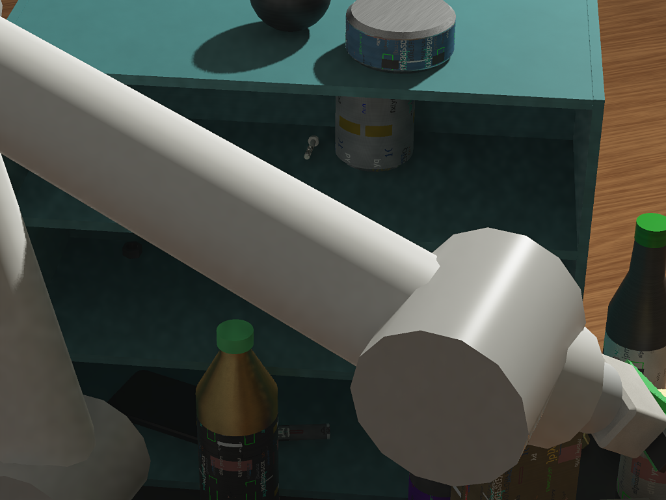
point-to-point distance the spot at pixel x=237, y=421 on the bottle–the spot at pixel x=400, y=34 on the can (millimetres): 342
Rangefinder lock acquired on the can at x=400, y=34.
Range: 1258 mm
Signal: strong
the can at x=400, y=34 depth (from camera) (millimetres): 1258
